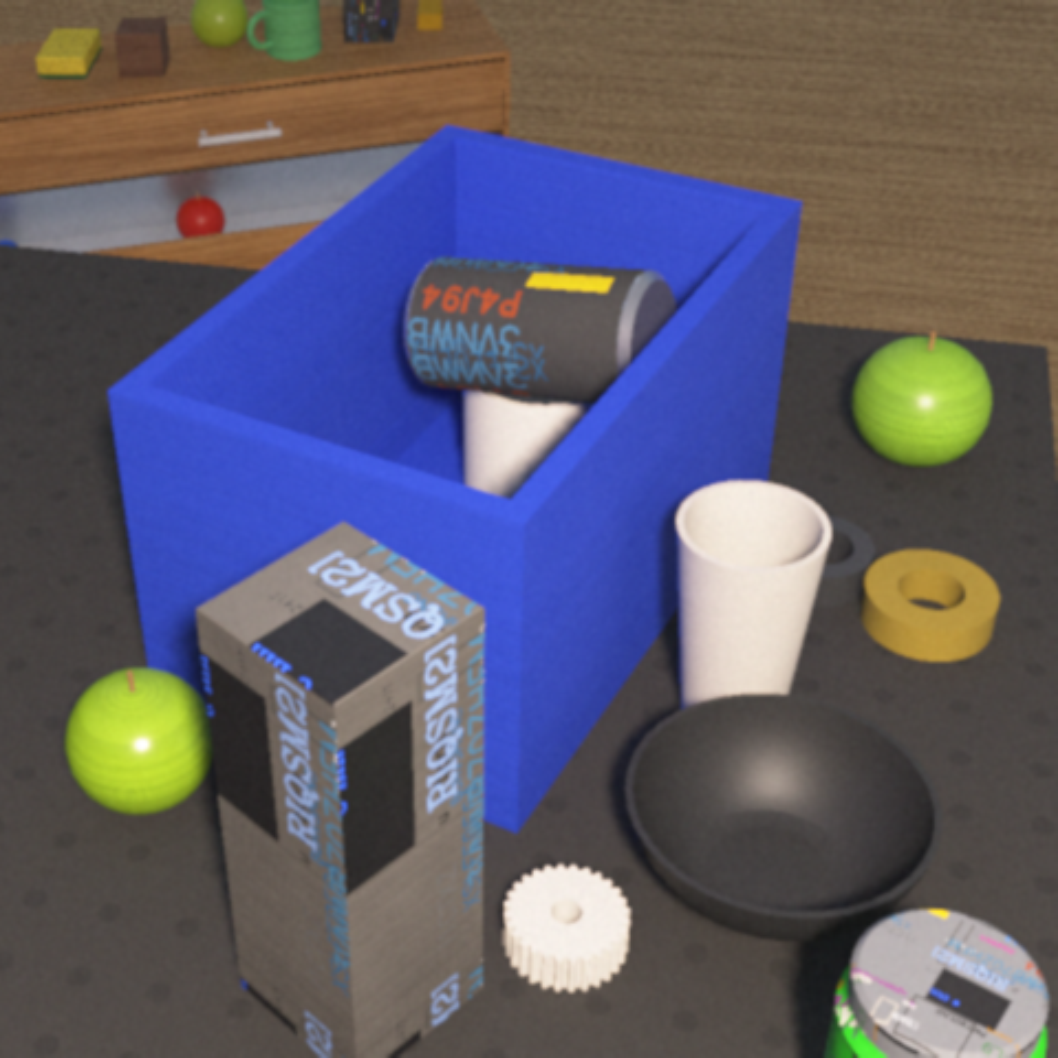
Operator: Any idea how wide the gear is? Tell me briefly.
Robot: About 4.8 cm.
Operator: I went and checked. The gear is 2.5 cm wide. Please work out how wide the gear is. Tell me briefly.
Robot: 2.5 cm
